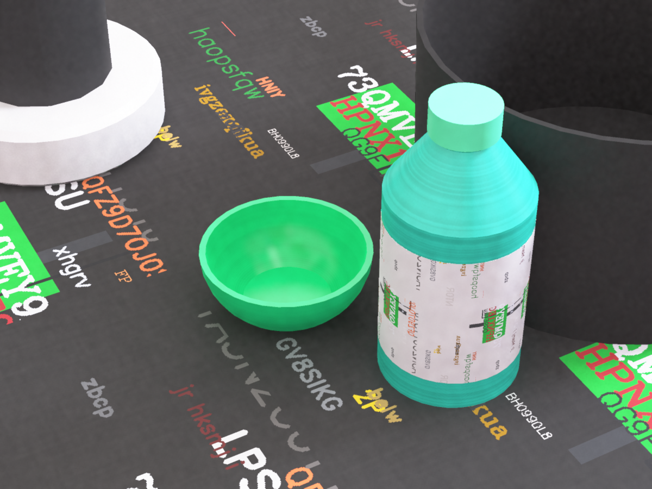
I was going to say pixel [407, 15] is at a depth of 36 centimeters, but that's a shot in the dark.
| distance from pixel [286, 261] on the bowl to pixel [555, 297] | 13.3 centimeters |
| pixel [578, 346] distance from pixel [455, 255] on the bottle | 11.5 centimeters |
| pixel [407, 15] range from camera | 89.8 centimeters |
